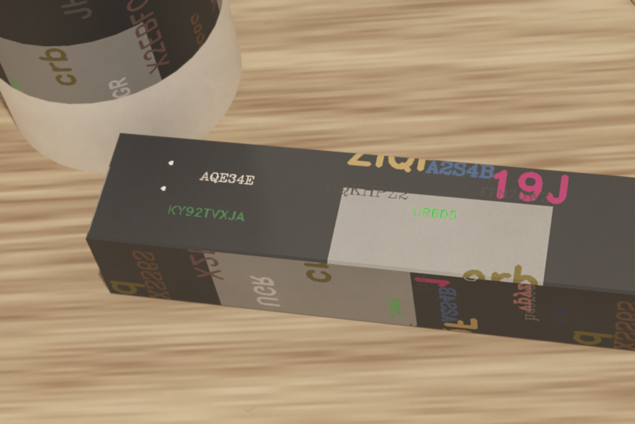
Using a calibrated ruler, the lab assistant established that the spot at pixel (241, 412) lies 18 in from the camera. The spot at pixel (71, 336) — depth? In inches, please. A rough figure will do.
19 in
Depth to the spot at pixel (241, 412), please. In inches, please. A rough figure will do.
18 in
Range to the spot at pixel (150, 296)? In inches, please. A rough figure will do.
19 in
